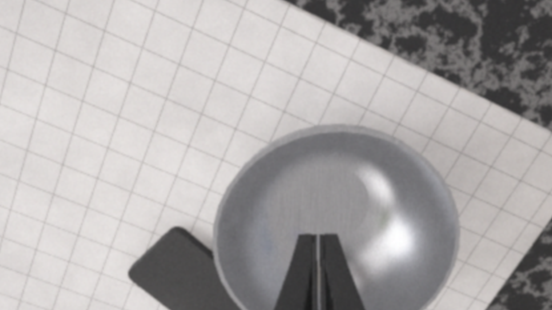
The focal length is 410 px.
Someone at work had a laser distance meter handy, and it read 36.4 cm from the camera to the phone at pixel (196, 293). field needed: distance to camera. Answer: The camera is 36.4 cm from the phone at pixel (196, 293).
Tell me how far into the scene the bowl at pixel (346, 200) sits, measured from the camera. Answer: Depth: 33.2 cm.
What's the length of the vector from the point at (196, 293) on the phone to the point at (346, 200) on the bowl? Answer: It comes to 15.4 cm.
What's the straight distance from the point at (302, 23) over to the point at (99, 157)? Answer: 19.1 cm
